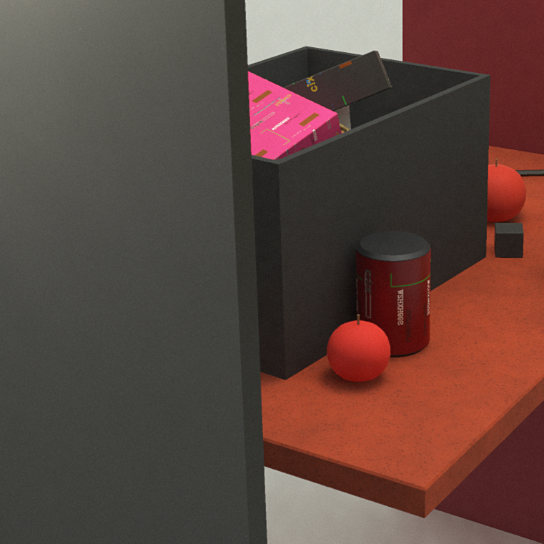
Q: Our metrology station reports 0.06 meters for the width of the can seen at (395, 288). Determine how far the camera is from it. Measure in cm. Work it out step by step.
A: True span = 6.0 cm (from the question)
Edge pixels: (357, 294), (429, 294)
Apparent span = 429 - 357 = 72 px
Focal length ≈ 1370 px
Depth = focal length · true span / apparent span = 1370 · 6.0 / 72 = 114.2 cm
